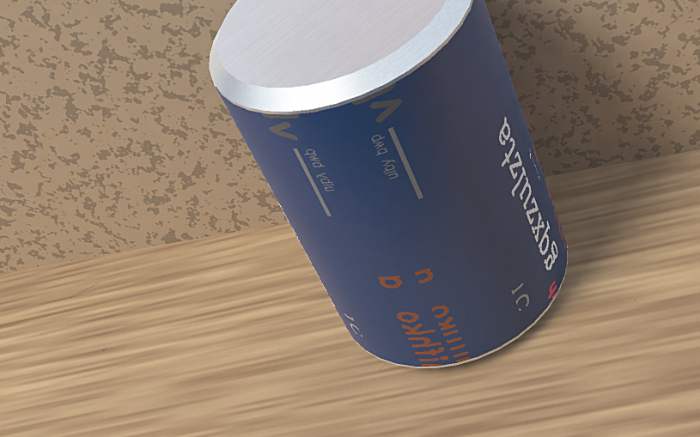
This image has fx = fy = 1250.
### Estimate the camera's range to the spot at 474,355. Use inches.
approximately 14.3 inches

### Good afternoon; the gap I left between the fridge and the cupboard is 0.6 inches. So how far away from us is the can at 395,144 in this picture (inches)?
approximately 12.2 inches

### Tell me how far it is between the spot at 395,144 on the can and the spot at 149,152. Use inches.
approximately 5.6 inches

